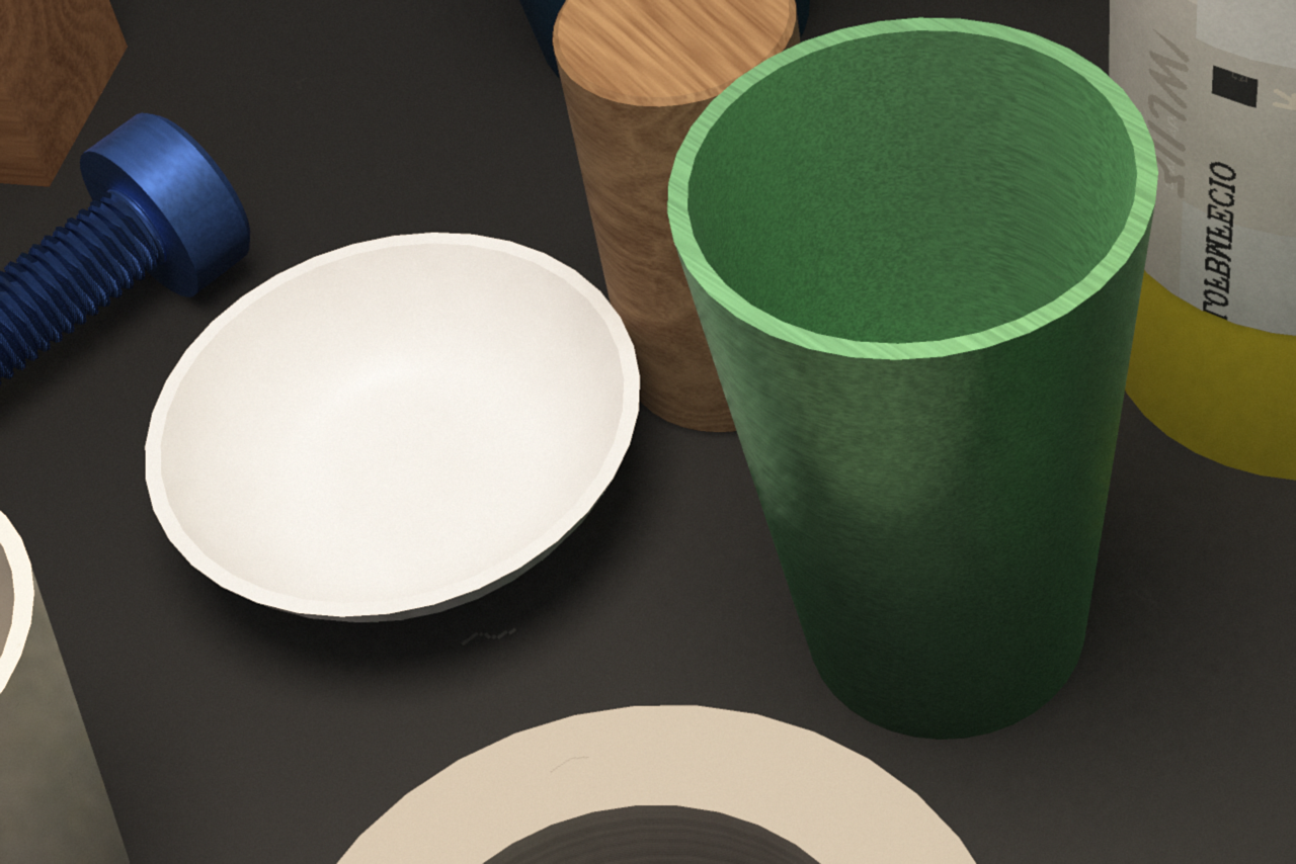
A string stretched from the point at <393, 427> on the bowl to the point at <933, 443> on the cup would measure 16.6 centimetres.
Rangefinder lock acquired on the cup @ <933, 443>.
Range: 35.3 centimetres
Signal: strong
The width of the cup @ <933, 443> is 6.6 centimetres.
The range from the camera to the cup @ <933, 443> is 35.3 centimetres.
